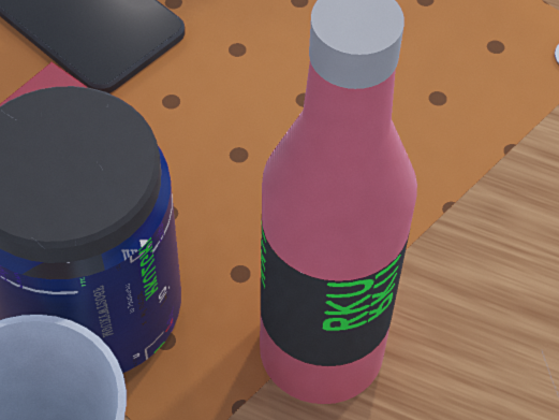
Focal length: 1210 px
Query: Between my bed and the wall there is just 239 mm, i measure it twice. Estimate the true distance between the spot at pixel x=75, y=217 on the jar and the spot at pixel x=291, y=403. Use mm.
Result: 152
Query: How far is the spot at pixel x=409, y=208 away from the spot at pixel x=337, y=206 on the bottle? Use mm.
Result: 34
